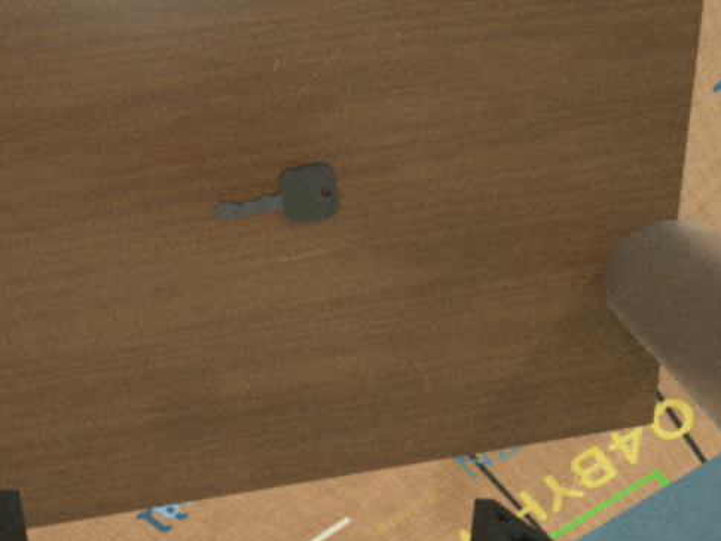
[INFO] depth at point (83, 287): 0.22m.
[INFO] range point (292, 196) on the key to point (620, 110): 0.13m.
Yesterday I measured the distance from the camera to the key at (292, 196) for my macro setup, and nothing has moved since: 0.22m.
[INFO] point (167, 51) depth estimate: 0.2m.
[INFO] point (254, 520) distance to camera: 0.29m.
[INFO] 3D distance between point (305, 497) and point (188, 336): 0.11m.
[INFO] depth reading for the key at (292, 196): 0.22m.
